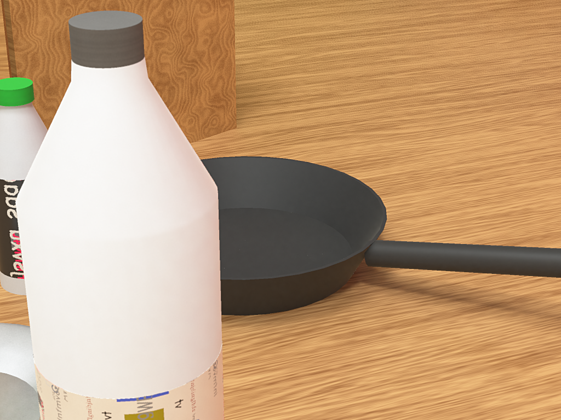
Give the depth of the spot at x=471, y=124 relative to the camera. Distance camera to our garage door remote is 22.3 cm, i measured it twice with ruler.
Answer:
Roughly 120.6 cm.
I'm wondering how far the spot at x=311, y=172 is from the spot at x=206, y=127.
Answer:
Roughly 21.8 cm.
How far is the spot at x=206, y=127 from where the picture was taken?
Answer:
Roughly 116.3 cm.
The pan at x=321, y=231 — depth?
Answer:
Roughly 95 cm.
